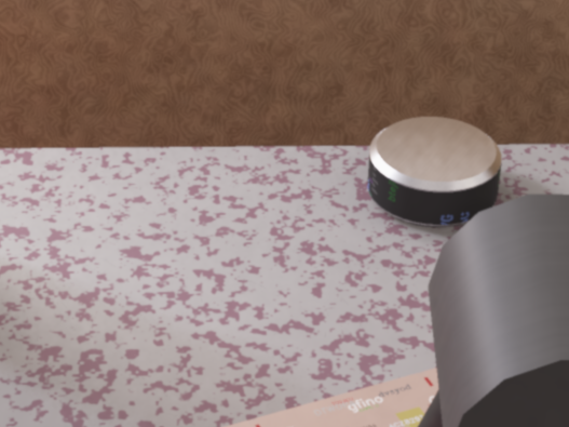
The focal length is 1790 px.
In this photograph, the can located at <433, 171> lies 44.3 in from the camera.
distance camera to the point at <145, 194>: 45.6 in
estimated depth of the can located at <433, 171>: 44.3 in
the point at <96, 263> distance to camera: 43.1 in
